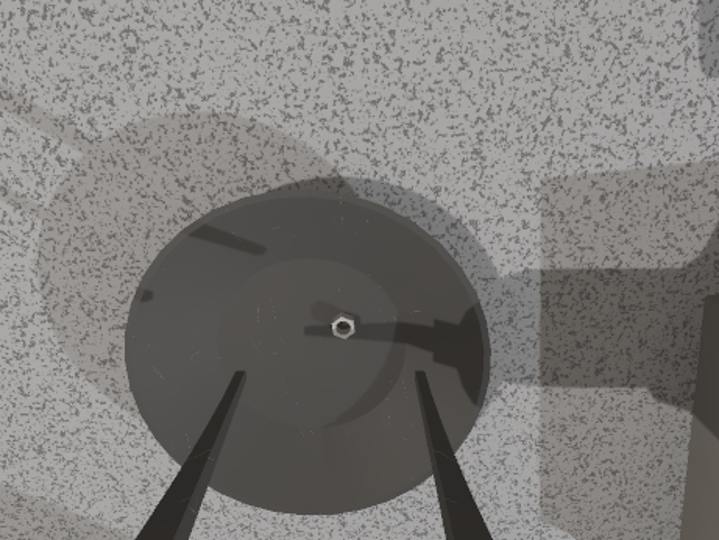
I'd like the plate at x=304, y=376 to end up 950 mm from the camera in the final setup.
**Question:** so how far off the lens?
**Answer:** It's 231 mm away.

